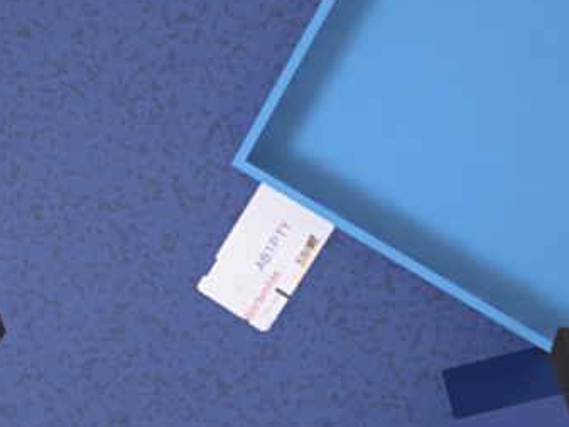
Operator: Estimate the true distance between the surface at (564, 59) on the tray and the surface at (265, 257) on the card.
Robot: Estimated: 22 cm.
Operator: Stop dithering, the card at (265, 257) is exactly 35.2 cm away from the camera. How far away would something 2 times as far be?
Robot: Going by the figure you gave, it's 70.4 cm.
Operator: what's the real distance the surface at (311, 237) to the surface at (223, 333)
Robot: Straight line: 8.8 cm.
